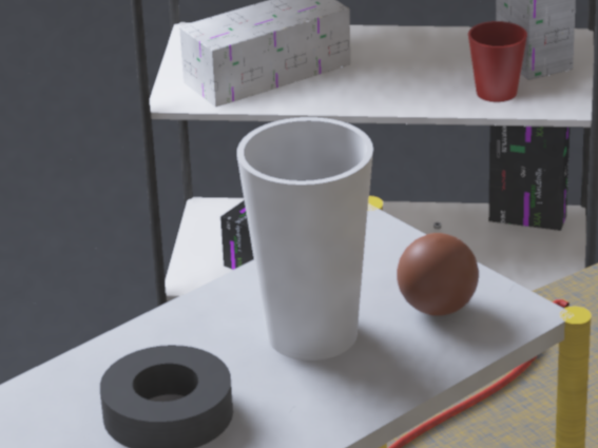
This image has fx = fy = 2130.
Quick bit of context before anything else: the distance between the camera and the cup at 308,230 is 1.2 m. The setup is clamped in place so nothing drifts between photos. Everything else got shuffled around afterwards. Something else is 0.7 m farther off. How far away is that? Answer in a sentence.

That would be 1.9 m.

